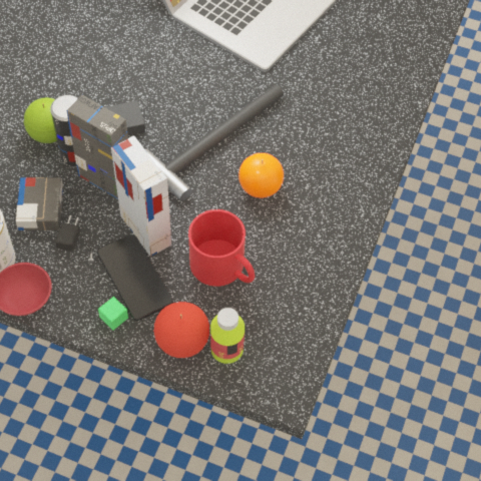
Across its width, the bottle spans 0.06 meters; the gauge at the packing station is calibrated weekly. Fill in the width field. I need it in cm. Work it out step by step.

Actual size = 6.0 cm (as stated)
So the width is 6.0 cm.
